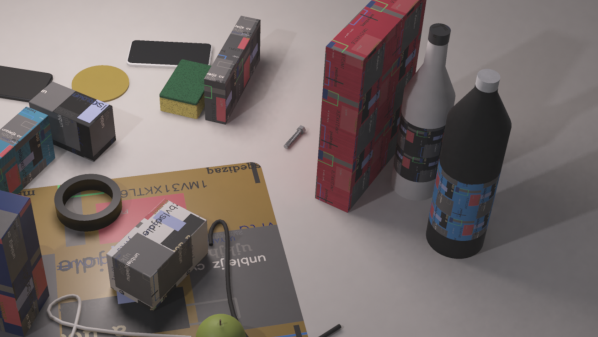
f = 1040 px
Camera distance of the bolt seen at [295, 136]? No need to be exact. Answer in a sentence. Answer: The camera is separated from the bolt seen at [295, 136] by 6 feet.
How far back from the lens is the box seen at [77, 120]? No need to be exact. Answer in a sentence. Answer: The camera is separated from the box seen at [77, 120] by 5 feet.
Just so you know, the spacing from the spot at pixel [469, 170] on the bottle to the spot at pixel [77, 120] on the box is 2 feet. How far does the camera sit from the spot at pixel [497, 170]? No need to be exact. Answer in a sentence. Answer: Relative to the camera, the spot at pixel [497, 170] sits at a depth of 5 feet.
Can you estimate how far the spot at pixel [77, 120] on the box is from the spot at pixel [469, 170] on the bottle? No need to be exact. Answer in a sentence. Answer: Between the spot at pixel [469, 170] on the bottle and the spot at pixel [77, 120] on the box, the distance is 2 feet.
